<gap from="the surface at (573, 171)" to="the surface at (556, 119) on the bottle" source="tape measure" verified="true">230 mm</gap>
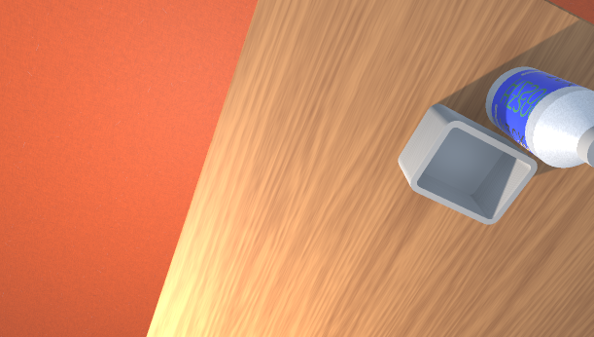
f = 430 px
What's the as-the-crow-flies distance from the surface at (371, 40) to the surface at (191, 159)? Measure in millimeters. 1141 mm.
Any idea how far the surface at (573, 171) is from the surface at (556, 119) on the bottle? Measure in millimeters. 230 mm.
